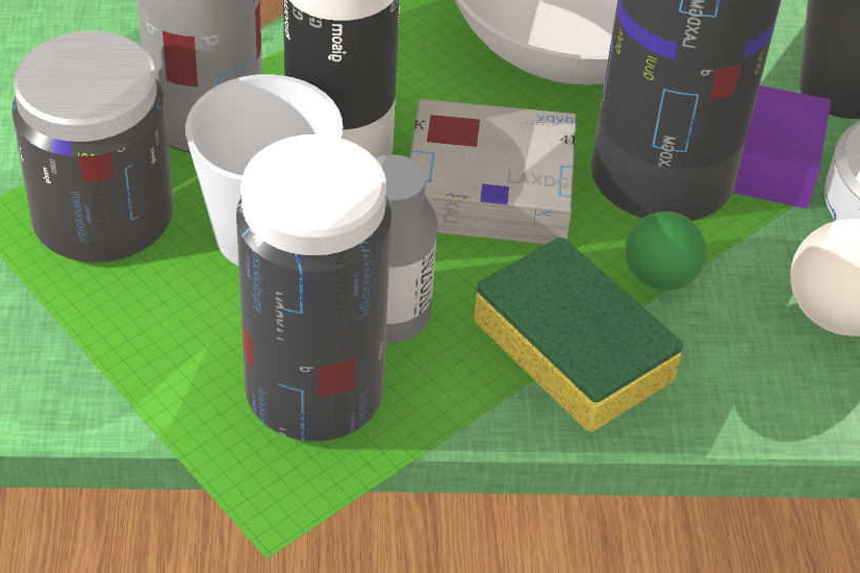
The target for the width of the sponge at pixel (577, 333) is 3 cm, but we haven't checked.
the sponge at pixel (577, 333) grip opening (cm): 6.2
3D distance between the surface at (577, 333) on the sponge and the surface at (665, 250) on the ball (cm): 6.9
